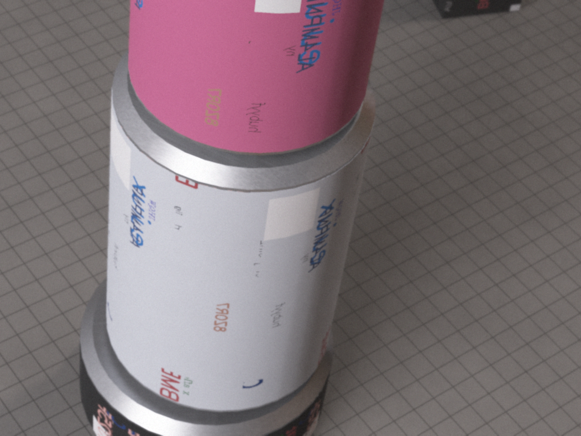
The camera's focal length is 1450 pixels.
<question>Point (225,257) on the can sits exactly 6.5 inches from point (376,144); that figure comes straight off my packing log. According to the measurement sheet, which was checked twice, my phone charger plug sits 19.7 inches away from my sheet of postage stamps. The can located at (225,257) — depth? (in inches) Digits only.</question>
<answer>12.3</answer>
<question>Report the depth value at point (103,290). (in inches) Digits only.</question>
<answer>15</answer>
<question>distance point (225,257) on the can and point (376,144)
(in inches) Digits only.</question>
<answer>6.5</answer>
